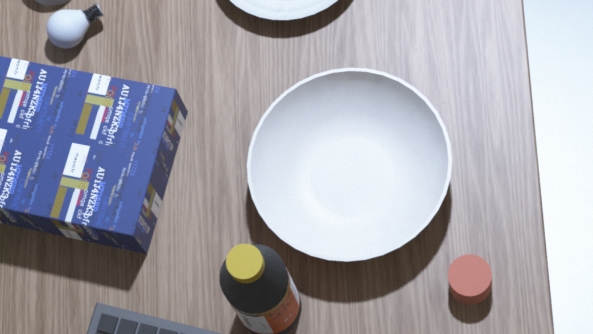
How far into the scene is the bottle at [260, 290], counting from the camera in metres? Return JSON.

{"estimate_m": 1.27}

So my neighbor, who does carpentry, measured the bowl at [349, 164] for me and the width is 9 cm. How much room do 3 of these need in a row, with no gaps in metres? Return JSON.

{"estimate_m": 0.27}

